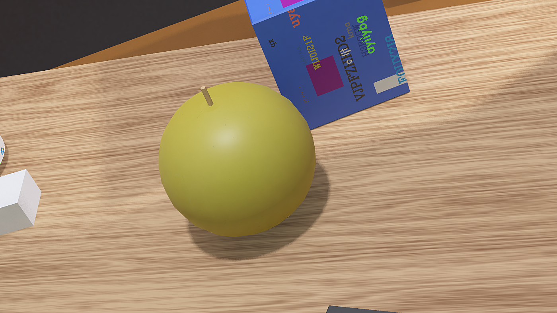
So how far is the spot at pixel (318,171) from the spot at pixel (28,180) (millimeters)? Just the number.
176
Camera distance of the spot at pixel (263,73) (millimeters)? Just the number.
578
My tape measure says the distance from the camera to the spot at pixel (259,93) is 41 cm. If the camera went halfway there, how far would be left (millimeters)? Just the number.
205
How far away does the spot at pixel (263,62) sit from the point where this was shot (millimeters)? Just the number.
540
